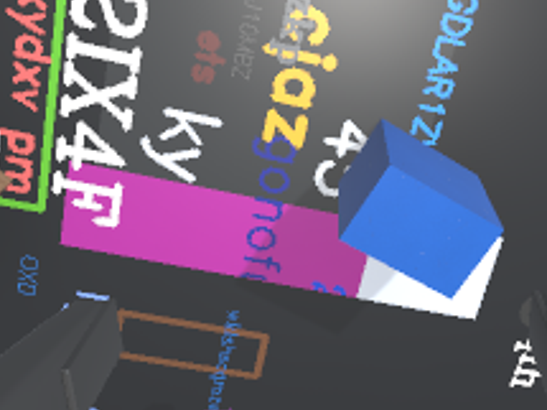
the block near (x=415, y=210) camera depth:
208 mm
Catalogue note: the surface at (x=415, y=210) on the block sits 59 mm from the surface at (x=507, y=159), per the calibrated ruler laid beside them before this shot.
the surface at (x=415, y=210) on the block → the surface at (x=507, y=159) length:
59 mm
